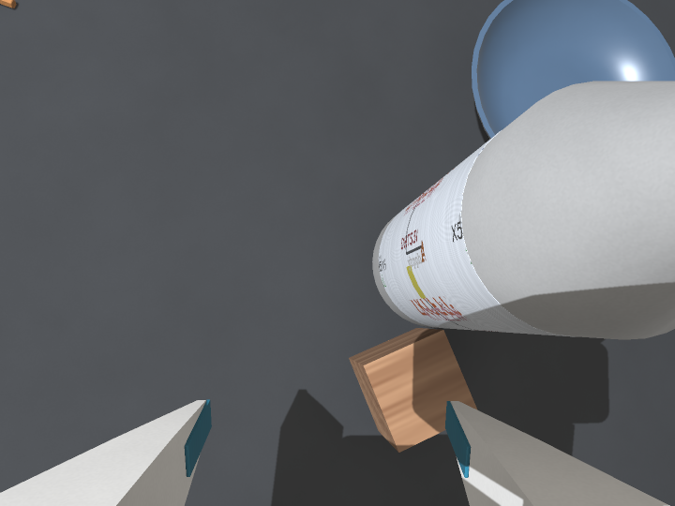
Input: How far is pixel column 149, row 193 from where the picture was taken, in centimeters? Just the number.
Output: 24.6
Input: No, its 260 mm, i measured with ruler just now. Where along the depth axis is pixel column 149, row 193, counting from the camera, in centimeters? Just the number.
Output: 26
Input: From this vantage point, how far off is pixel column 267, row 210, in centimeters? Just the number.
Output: 26.8
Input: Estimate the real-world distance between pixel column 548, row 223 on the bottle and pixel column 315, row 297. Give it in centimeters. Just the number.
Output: 16.8
